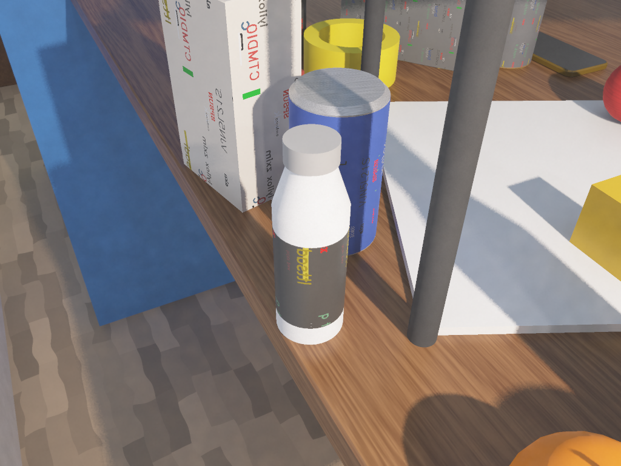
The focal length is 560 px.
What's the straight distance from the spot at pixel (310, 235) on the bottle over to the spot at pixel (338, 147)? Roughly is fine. 0.05m
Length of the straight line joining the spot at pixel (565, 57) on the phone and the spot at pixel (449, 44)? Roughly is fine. 0.15m
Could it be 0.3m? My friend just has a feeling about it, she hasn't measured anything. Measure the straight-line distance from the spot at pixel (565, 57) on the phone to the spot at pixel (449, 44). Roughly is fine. 0.15m
